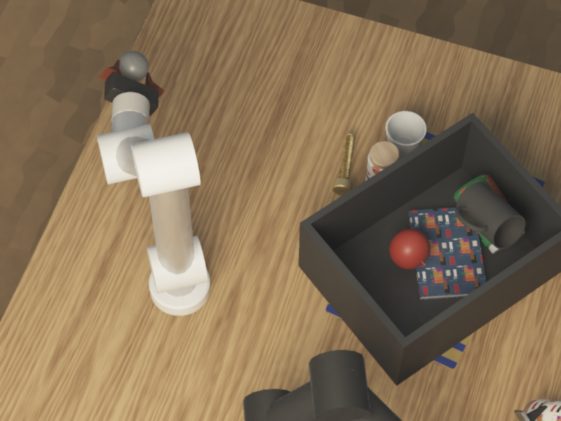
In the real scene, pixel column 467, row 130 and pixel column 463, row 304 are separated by 0.4 m, point to point.
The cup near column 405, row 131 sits 2.9 m from the camera.
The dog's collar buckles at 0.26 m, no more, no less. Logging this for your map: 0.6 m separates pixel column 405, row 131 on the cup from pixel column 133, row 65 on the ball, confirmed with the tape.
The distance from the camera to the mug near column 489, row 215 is 2.7 m.
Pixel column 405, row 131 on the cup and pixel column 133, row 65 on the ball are 0.6 m apart.
